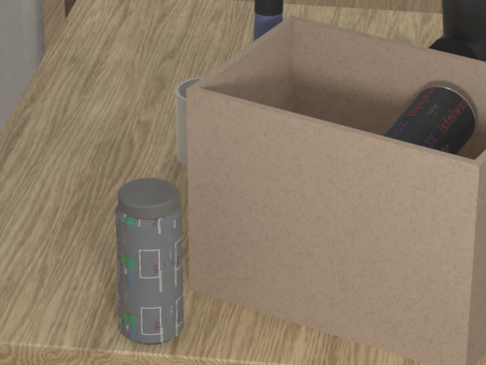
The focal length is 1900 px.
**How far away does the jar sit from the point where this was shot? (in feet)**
5.7 ft

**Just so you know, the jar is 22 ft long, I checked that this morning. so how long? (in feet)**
22 ft can't be right. It looks like about 0.5 ft.

